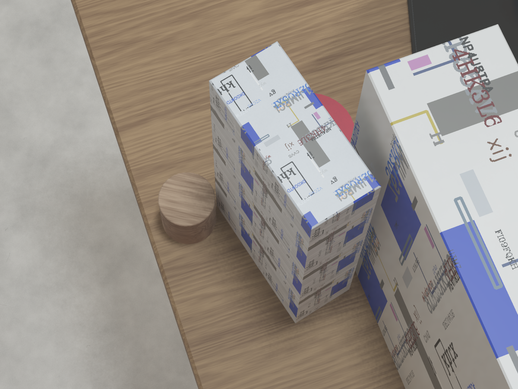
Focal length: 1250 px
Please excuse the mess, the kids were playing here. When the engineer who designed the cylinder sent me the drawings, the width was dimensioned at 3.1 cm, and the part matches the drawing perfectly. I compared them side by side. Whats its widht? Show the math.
True size = 3.1 cm (as stated)
So the width is 3.1 cm.
